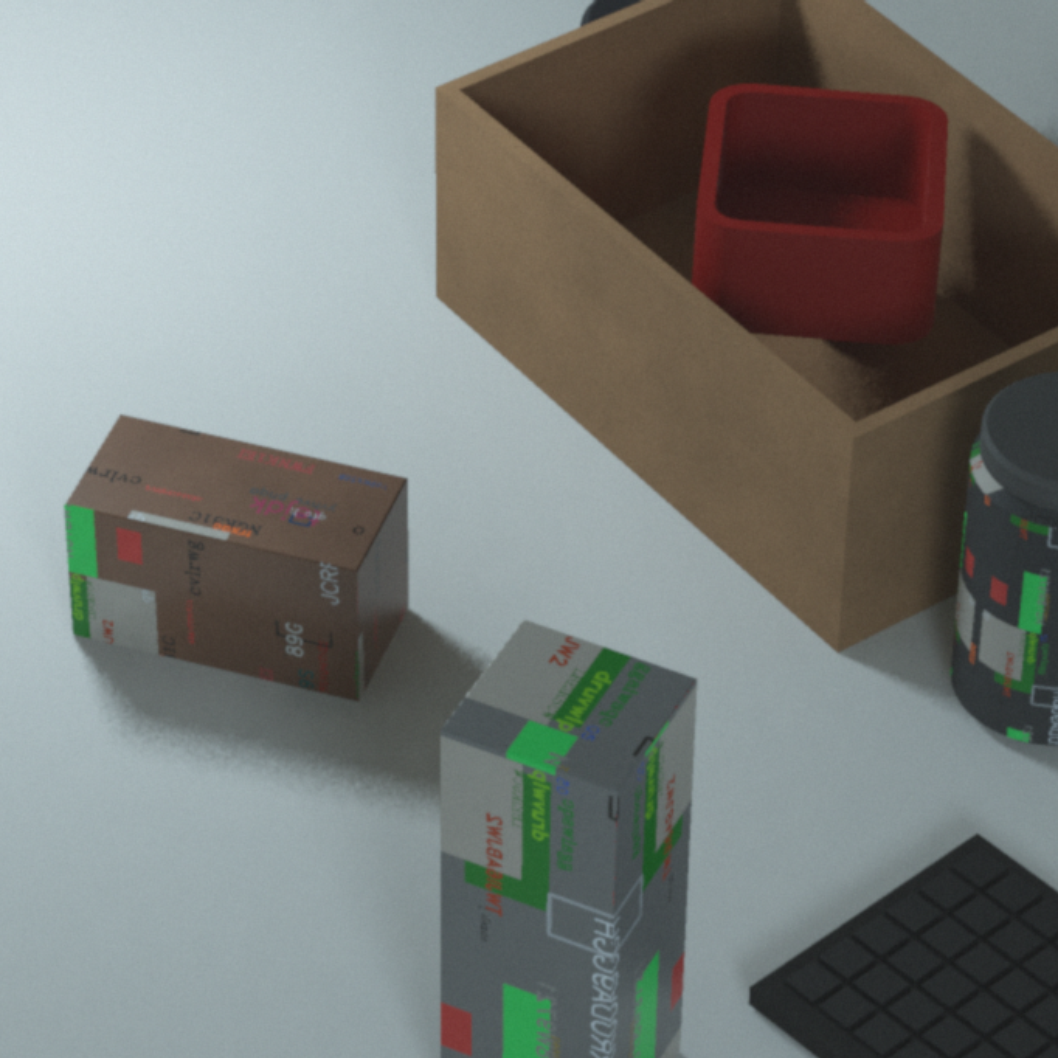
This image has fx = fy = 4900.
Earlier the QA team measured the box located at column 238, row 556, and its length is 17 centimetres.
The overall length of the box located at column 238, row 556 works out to 17 centimetres.
